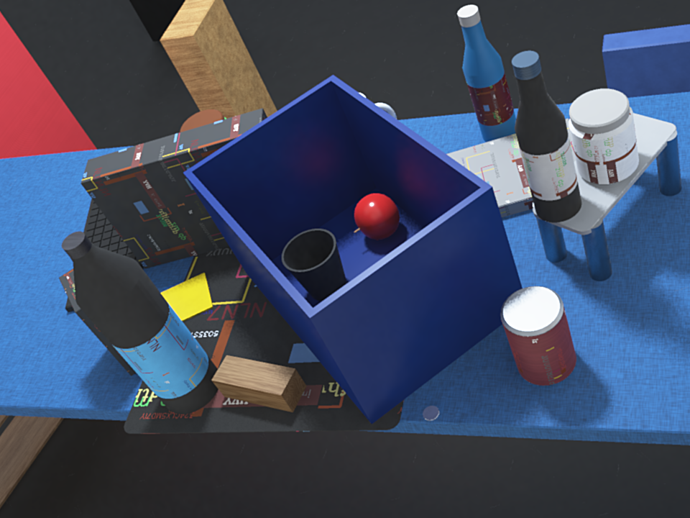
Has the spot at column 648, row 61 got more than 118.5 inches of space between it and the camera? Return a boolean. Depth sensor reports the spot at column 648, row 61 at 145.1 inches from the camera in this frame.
true
